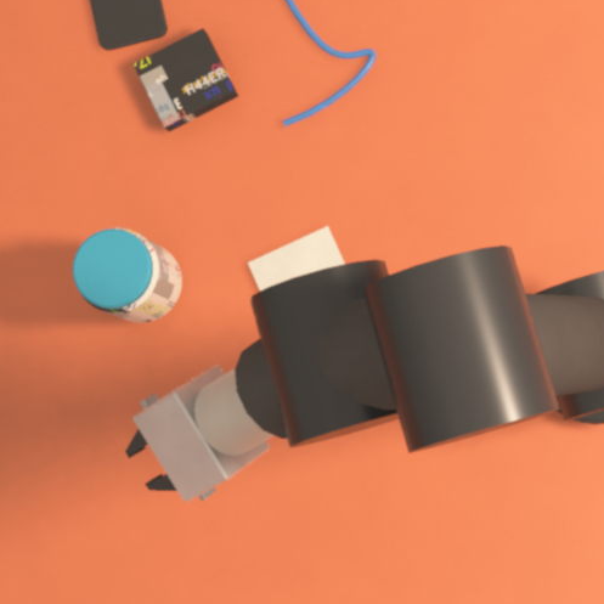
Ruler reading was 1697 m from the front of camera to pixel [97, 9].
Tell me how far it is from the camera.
1697 m can't be right. It looks like about 1697 mm.
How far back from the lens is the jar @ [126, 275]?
1542 mm
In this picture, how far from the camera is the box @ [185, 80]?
1661 mm
